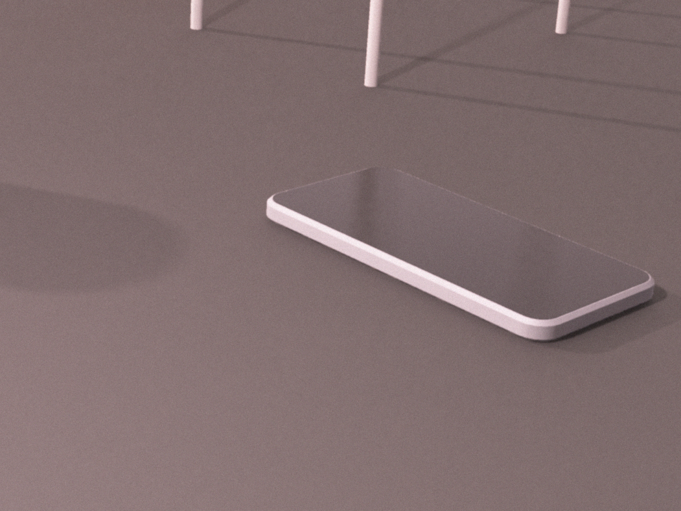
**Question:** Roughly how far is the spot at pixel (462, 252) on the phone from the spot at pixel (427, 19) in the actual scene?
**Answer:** 35.5 cm

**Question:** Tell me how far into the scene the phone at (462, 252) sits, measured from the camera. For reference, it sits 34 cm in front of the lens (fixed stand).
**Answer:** 34 cm

